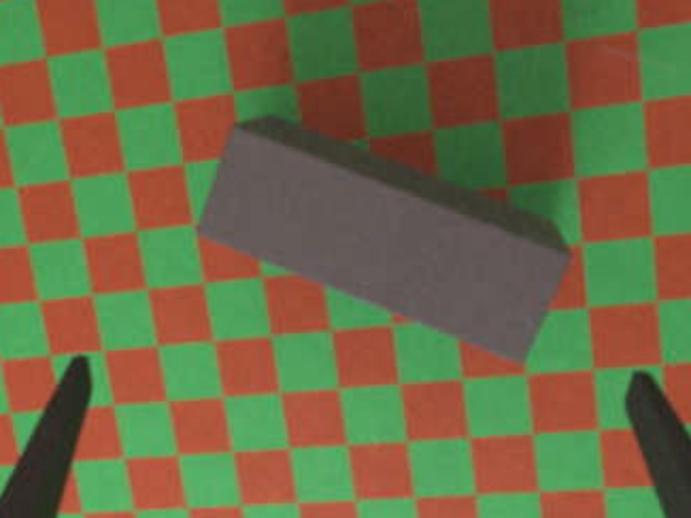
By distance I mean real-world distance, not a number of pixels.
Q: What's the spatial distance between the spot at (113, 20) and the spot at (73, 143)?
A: About 52mm, straight-line.
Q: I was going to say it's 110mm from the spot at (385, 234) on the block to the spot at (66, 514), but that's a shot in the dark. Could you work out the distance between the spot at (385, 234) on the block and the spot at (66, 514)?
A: roughly 214mm
